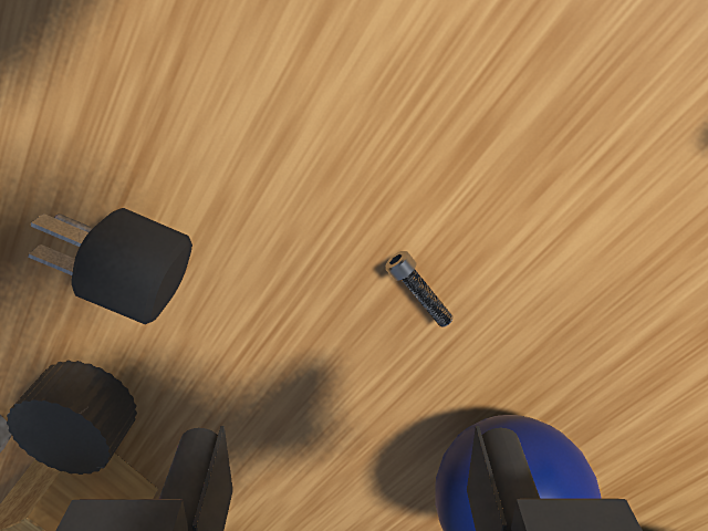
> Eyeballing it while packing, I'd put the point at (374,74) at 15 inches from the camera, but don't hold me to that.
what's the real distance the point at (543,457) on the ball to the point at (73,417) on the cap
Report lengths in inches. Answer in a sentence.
From the point at (543,457) on the ball to the point at (73,417) on the cap it is 7 inches.
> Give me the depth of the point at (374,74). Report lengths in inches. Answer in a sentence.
The distance from the camera to the point at (374,74) is 6.2 inches.
